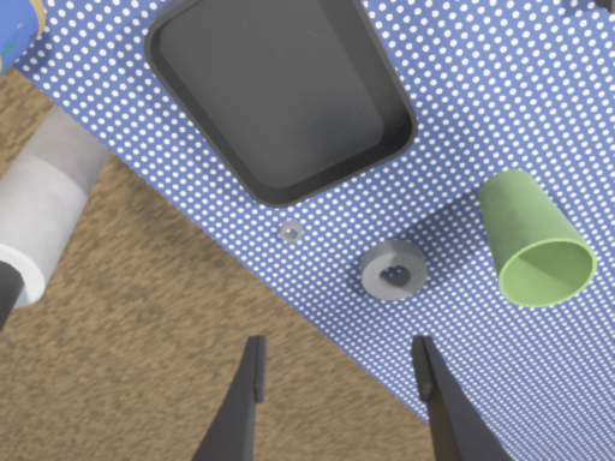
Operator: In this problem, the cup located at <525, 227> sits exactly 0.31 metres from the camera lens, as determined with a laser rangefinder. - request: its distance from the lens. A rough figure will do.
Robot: 0.31 metres
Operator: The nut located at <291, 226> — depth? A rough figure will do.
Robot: 0.38 metres
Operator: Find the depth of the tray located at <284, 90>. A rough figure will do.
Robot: 0.32 metres
